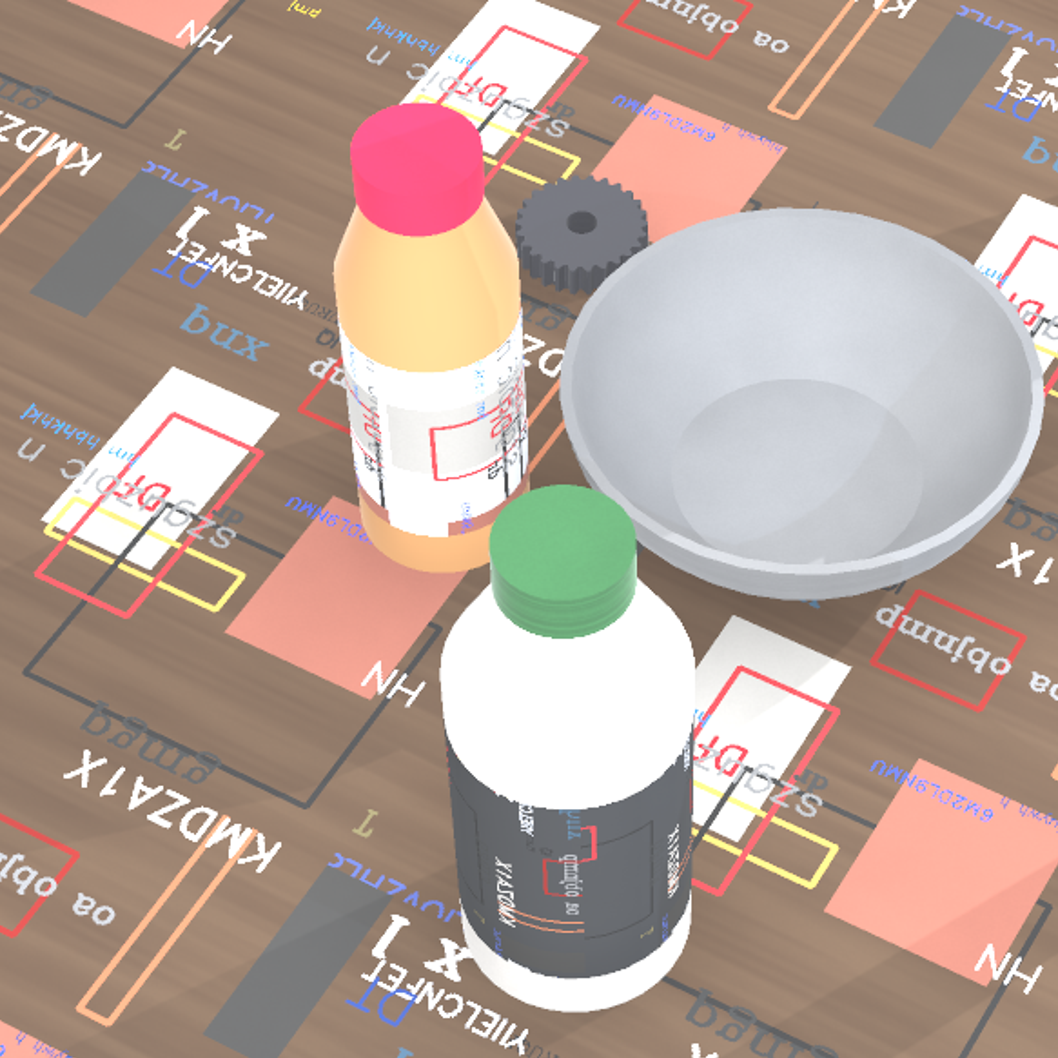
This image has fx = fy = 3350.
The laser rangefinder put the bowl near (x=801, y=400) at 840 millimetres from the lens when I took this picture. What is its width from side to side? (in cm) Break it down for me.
Distance from the camera: about 84.0 cm, as given
Edge pixels: (561, 404), (1042, 404)
Span in the image = 1042 - 561 = 481 px
True span = distance from the camera * span in the image / focal length = 84.0 * 481 / 3350 = 12.1 cm
